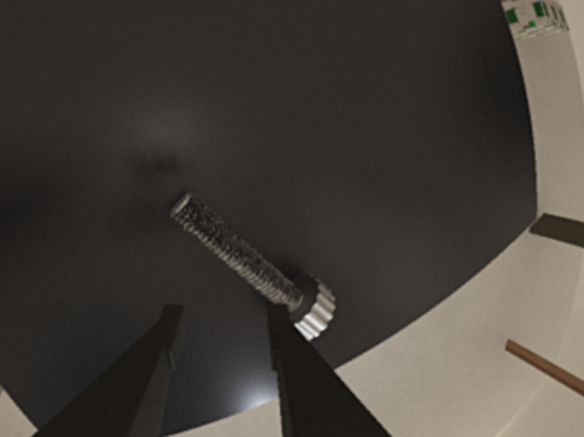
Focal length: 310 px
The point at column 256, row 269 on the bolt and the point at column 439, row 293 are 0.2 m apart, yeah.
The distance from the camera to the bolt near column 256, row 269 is 0.16 m.
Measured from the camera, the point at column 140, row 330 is 0.166 m away.
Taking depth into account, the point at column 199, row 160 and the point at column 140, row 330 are 0.11 m apart.
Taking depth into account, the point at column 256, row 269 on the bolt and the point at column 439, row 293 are 0.2 m apart.
